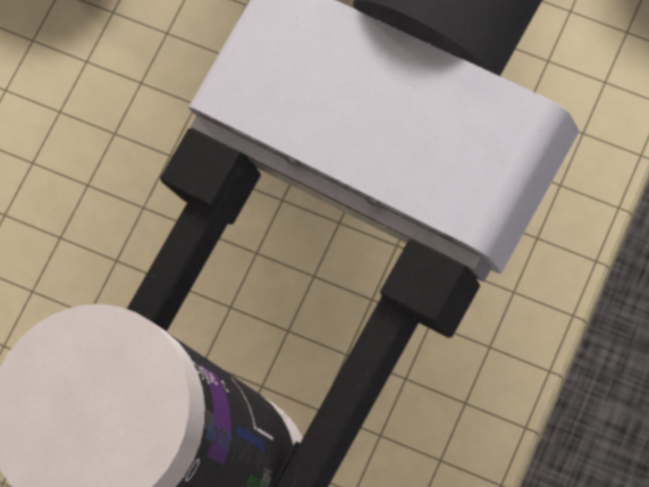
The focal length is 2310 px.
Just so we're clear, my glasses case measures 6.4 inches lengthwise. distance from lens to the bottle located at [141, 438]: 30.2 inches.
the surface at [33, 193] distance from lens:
51.4 inches.
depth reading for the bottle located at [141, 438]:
30.2 inches.
